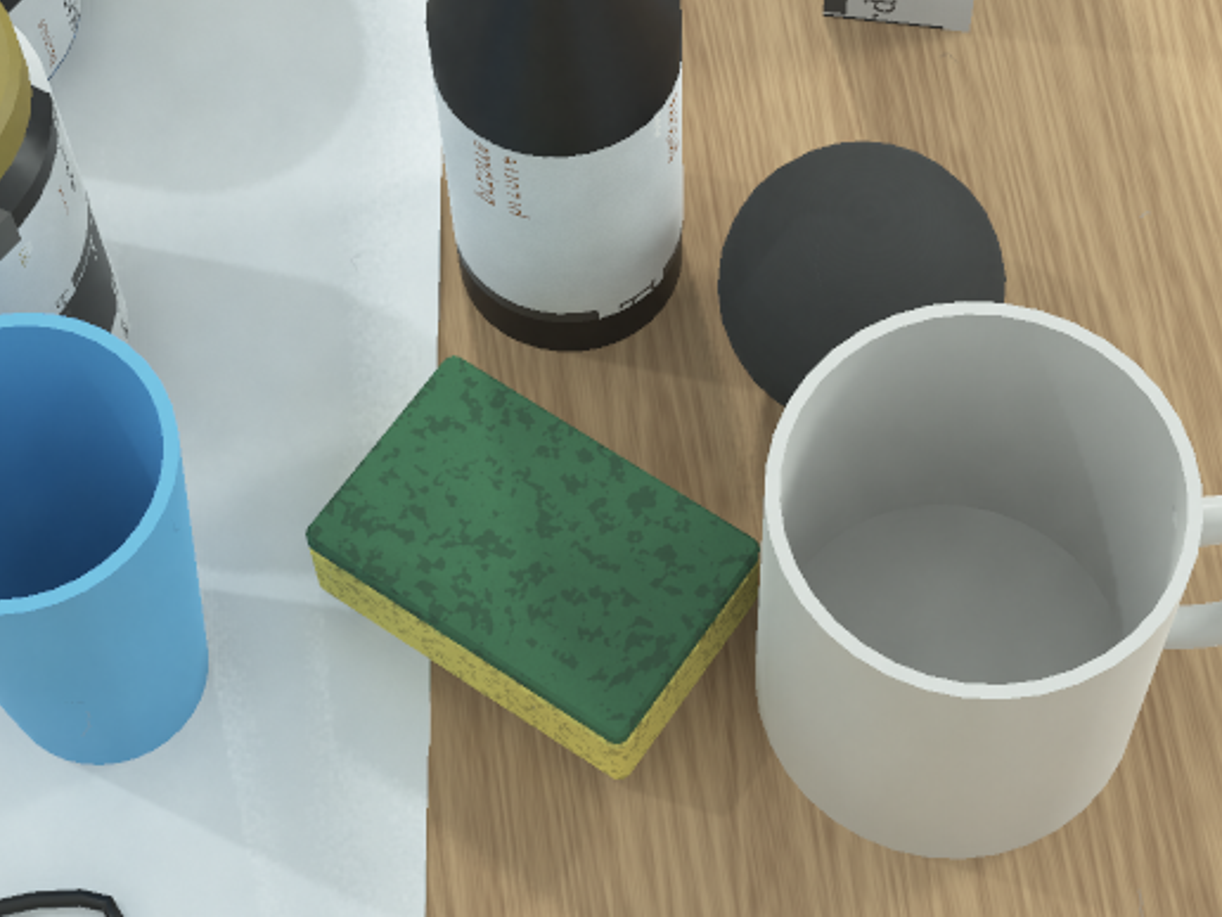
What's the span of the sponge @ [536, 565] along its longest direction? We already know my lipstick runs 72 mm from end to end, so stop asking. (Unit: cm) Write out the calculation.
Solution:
Depth ≈ 66.0 cm
Edges: (367, 453), (703, 671)
Size in pixels = √((703 − 367)² + (671 − 453)²) = 401 px
Focal length ≈ 2950 px
True size = depth × size in pixels / focal length = 66.0 × 401 / 2950 = 9.0 cm
